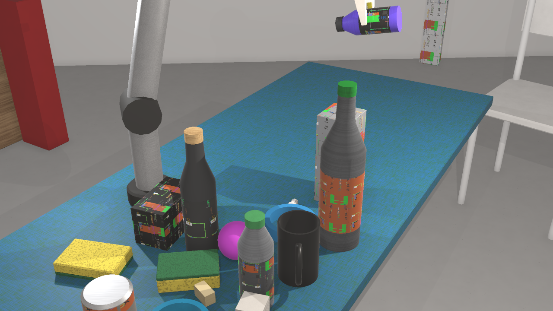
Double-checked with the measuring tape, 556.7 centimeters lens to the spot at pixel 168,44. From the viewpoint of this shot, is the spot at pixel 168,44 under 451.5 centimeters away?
No.
